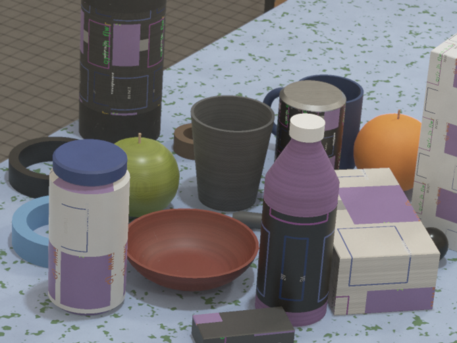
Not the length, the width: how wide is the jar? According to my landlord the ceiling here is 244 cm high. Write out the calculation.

Distance: about 151.0 cm
Opposite edges: (49, 226), (127, 228)
Apparent span = sqrt((127 - 49)^2 + (228 - 226)^2) = 78 px
Focal length: about 1730 px
True span = distance * apparent span / focal length = 151.0 * 78 / 1730 = 6.8 cm
